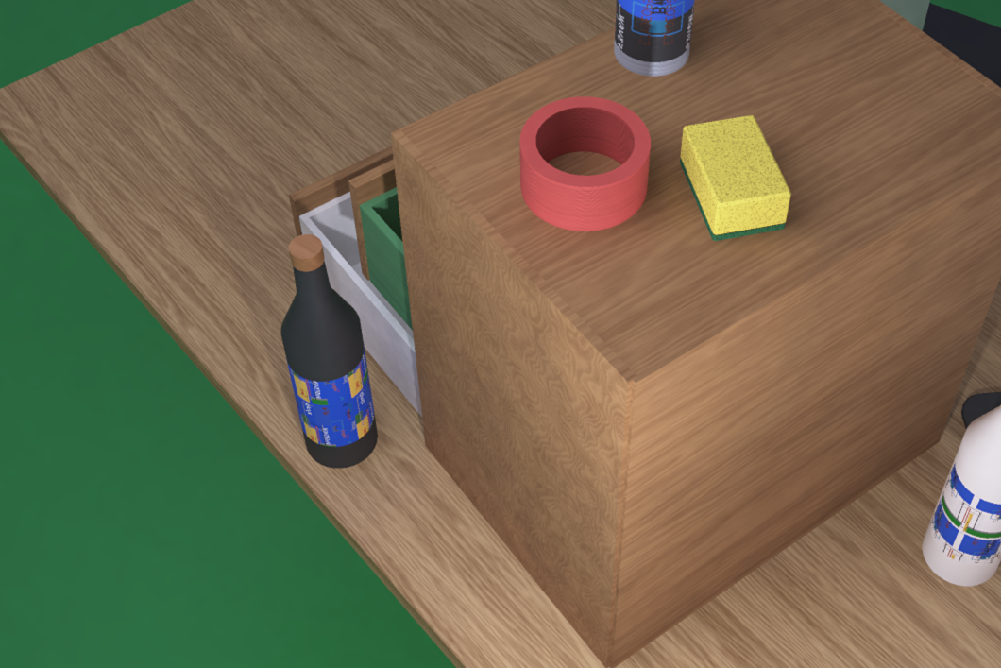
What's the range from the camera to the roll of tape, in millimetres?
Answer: It's about 1138mm away.
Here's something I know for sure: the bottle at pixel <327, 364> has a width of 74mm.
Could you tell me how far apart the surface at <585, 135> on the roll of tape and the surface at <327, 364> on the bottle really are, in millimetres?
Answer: Straight line: 376mm.
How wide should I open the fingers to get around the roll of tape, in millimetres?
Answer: 96mm wide.
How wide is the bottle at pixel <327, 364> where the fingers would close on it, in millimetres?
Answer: Based on your figure, 74mm.
